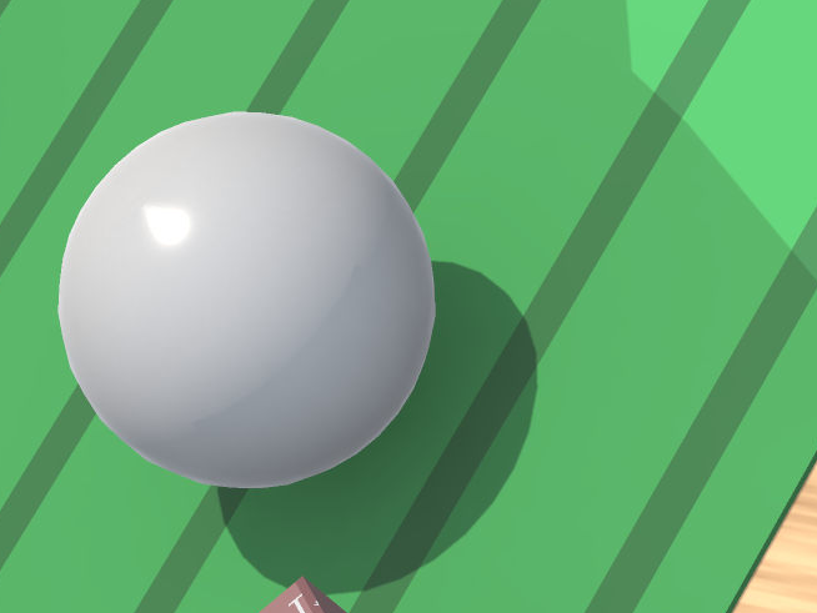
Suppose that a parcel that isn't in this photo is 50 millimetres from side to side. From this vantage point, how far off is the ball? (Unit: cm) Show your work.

Real size ~ 4.2 cm
Endpoints: (113, 167), (380, 433)
Size in the image = sqrt((380 - 113)**2 + (433 - 167)**2) = 377 px
Focal length ~ 3840 px
Distance = focal length * real size / size in the image = 3840 * 4.2 / 377 = 42.8 cm
